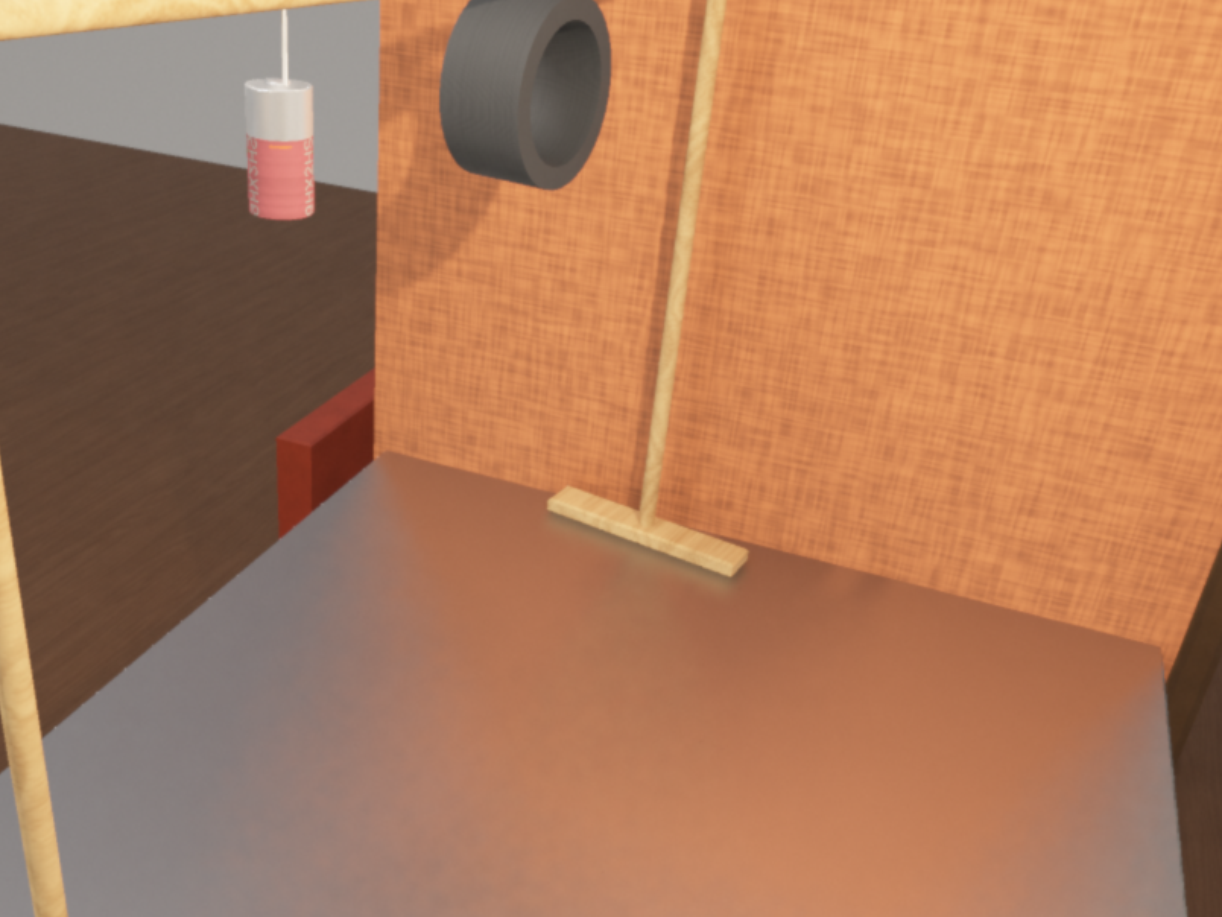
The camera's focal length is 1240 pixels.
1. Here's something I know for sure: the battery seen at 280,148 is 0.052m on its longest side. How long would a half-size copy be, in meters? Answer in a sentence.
That would be 0.026m.
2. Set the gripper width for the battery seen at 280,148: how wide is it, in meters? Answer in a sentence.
Edge to edge, the battery seen at 280,148 spans 0.025m.
